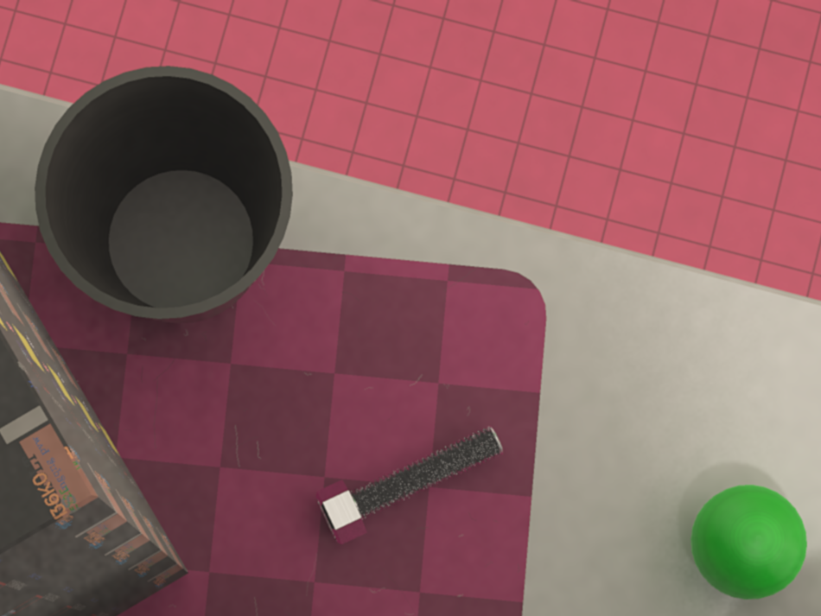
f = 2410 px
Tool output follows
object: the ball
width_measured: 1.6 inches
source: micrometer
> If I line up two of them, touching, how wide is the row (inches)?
3.2 inches
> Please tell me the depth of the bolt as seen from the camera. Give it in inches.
34.7 inches
